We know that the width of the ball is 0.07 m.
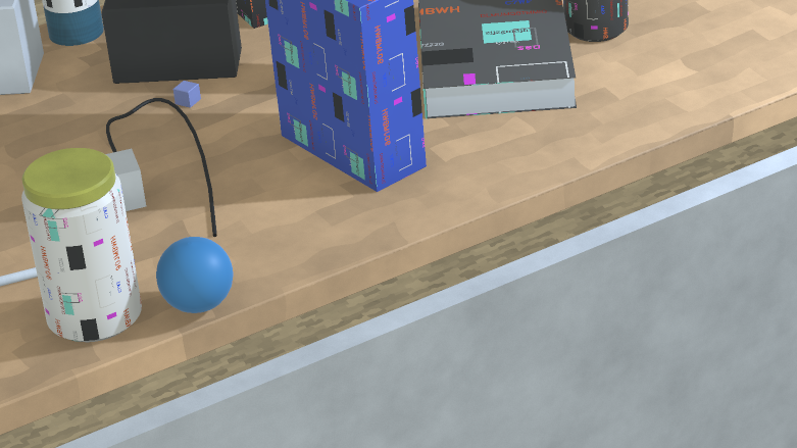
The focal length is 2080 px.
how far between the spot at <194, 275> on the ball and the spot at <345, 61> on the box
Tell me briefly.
0.28 m

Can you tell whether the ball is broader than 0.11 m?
No

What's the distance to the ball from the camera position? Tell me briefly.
Depth: 1.9 m.

